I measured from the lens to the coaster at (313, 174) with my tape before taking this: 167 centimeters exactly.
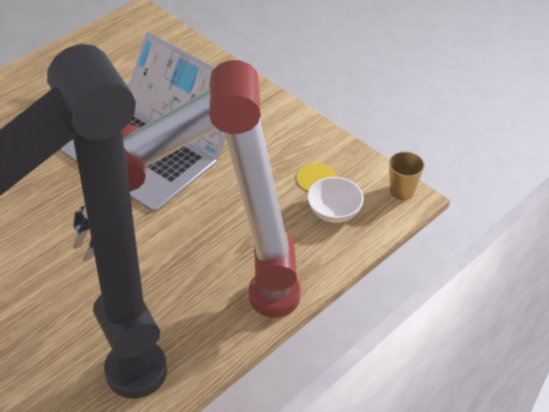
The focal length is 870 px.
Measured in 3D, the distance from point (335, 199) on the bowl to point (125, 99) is 74 centimeters.
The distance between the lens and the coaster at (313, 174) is 167 centimeters.
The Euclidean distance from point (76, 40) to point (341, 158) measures 69 centimeters.
